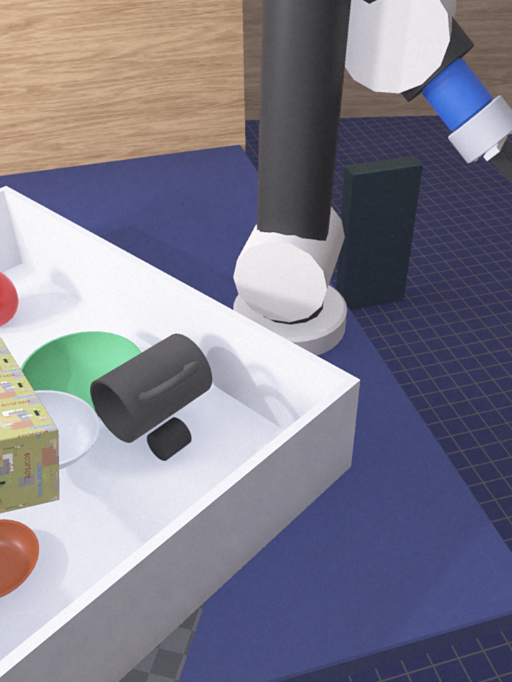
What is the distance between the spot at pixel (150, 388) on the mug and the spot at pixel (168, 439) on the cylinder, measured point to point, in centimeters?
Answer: 6.1 cm.
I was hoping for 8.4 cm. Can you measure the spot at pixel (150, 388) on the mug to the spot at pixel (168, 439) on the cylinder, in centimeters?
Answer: 6.1 cm.
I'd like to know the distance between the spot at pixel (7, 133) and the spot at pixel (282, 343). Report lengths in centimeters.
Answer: 79 cm.
